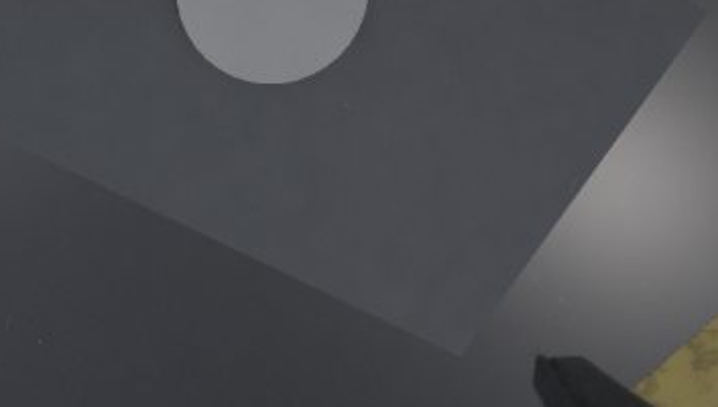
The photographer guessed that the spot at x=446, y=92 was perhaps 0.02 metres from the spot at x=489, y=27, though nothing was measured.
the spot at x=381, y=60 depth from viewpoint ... 0.42 metres.
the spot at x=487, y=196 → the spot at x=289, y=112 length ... 0.11 metres.
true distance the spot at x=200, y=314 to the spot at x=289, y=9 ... 0.16 metres.
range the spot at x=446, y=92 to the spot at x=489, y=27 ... 0.04 metres.
